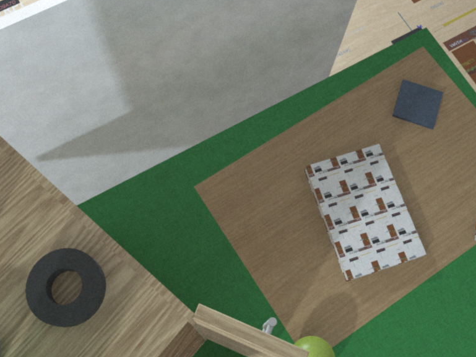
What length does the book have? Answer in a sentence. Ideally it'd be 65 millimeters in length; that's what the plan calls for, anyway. Along its longest axis, the book measures 227 millimeters.
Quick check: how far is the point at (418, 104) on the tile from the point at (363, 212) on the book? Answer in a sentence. The point at (418, 104) on the tile and the point at (363, 212) on the book are 269 millimeters apart.
